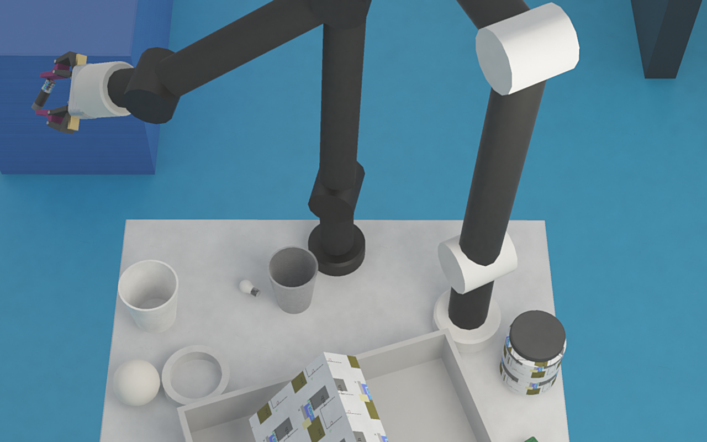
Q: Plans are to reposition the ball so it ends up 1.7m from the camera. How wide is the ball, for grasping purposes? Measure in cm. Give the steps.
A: Depth ≈ 176.0 cm
Endpoints: (112, 382), (159, 382)
Apparent size = 159 - 112 = 47 px
Focal length ≈ 1250 px
Actual size = depth · apparent size / focal length = 176.0 · 47 / 1250 = 6.6 cm
